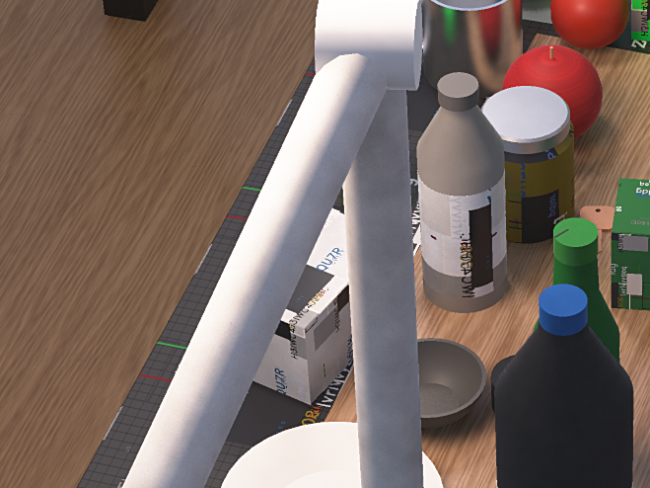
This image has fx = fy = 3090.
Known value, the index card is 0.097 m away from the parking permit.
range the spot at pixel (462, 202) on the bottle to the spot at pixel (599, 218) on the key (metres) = 0.18
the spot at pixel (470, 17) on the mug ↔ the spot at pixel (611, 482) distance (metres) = 0.64
